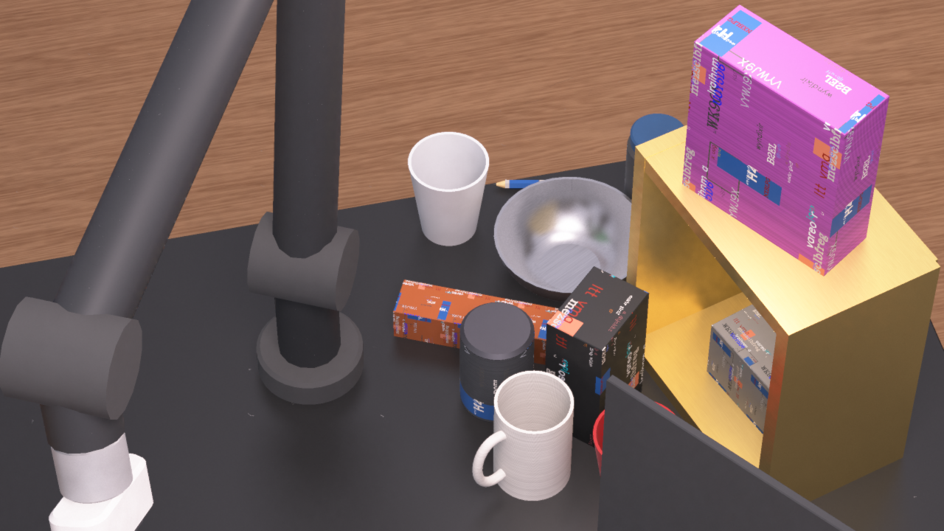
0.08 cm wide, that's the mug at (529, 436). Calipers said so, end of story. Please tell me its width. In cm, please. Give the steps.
0.08 cm can't be right, so I'll go by the picture.
Depth ≈ 272.5 cm
Opposite edges: (494, 422), (570, 448)
Span in pixels = √((570 − 494)² + (448 − 422)²) = 80 px
Focal length ≈ 2810 px
Real span = depth × span in pixels / focal length = 272.5 × 80 / 2810 = 7.8 cm
